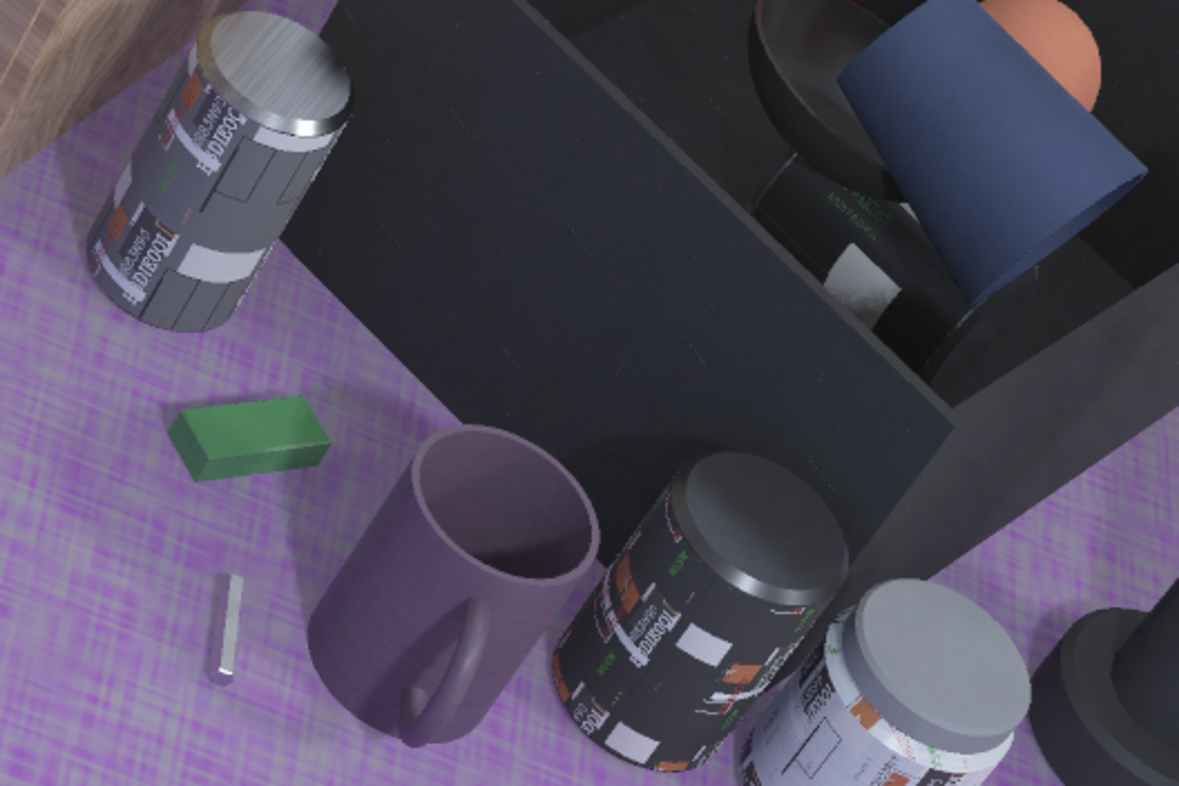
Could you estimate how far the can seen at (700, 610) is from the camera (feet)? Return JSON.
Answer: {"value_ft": 5.6}
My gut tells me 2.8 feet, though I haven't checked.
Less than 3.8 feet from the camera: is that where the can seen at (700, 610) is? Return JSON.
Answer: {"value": false}
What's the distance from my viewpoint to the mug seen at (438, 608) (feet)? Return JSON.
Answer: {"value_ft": 5.5}
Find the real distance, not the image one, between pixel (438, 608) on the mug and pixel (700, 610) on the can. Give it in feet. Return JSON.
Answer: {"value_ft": 0.3}
